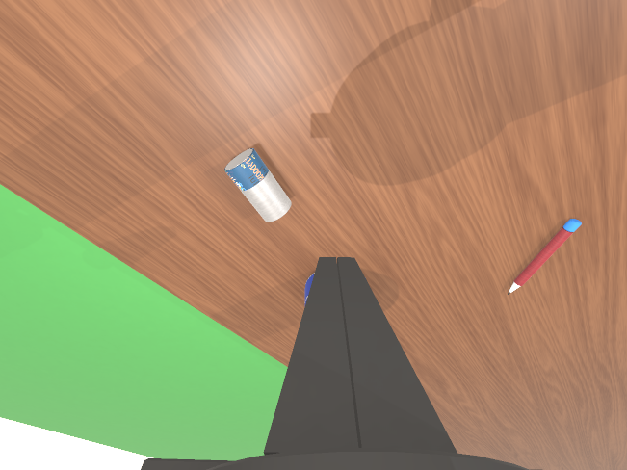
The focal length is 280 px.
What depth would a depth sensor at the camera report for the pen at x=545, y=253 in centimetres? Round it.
26 cm
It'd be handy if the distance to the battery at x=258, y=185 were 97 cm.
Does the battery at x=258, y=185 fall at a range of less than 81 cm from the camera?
yes
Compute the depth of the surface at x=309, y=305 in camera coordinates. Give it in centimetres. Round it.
9 cm
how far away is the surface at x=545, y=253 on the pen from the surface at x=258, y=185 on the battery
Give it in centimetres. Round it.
27 cm
